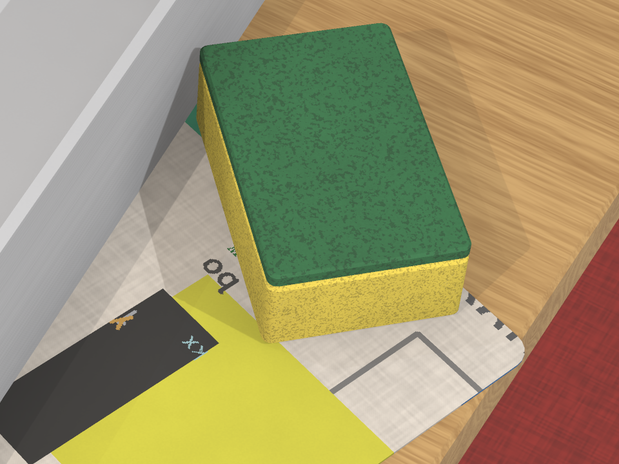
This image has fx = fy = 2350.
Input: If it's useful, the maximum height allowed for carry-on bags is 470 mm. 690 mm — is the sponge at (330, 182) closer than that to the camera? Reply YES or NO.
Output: NO
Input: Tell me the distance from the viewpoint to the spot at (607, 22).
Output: 931 mm
